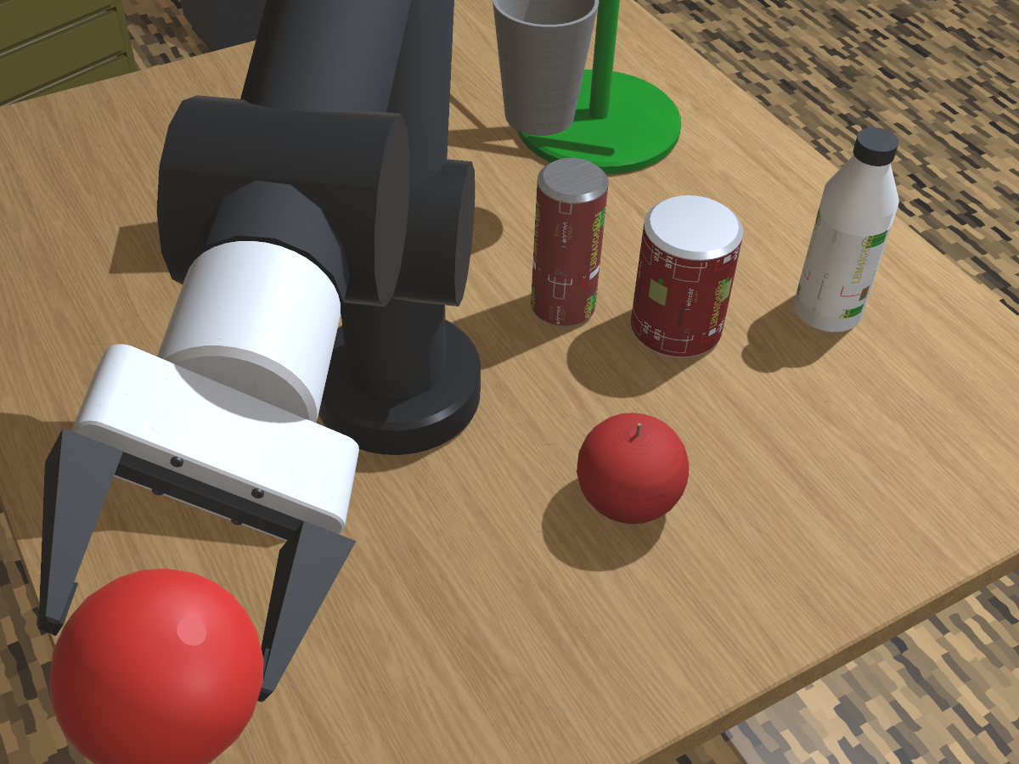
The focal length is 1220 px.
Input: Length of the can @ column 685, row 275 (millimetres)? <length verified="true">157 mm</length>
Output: 157 mm
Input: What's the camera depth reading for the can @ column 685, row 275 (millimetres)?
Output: 1134 mm
